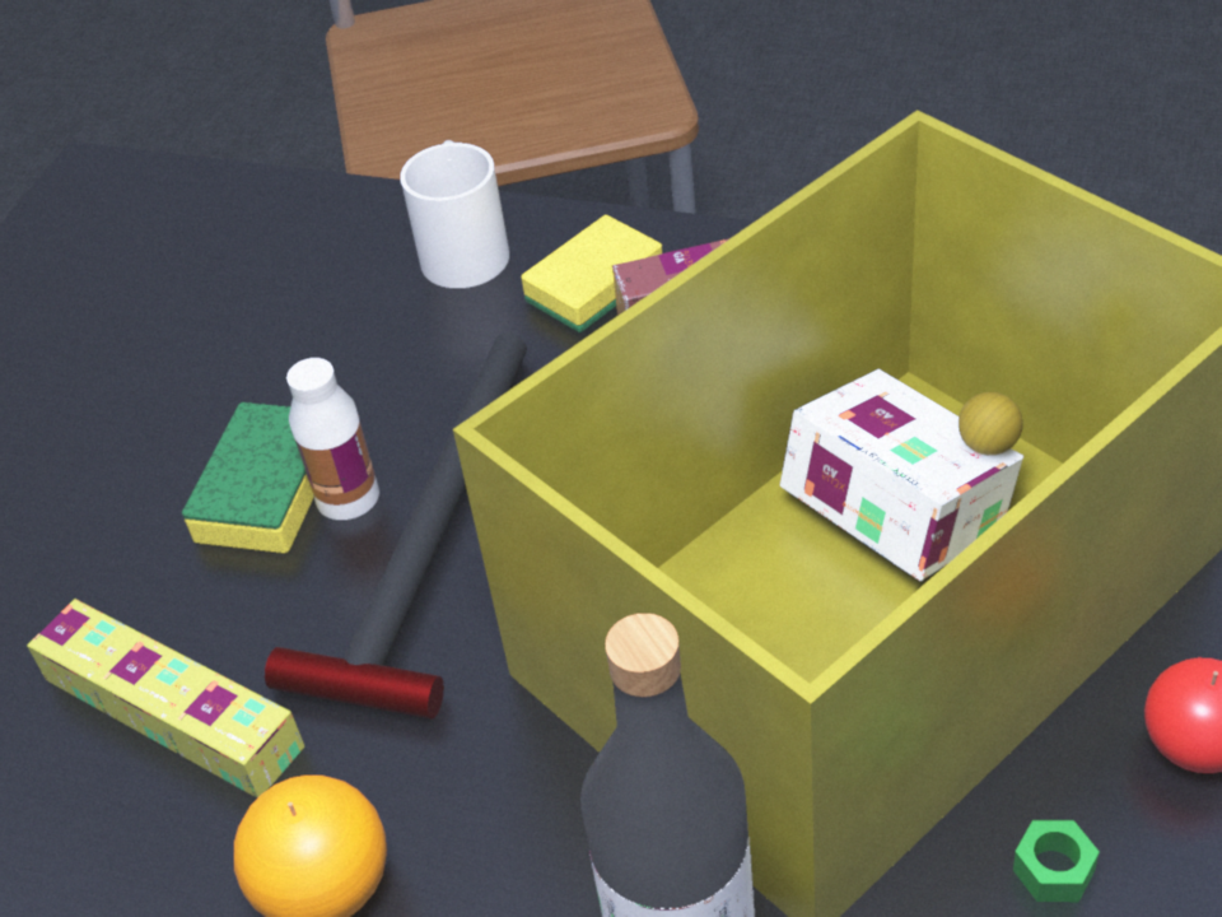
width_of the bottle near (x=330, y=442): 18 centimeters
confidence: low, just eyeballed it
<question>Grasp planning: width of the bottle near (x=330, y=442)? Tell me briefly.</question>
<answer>4.4 centimeters or so.</answer>
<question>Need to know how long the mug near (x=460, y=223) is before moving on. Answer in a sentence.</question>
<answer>I make the mug near (x=460, y=223) about 11.2 centimeters.</answer>
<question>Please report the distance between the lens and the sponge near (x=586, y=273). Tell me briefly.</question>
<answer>Estimated at 129.1 centimeters.</answer>
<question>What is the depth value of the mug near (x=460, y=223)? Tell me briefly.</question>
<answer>Roughly 129 centimeters.</answer>
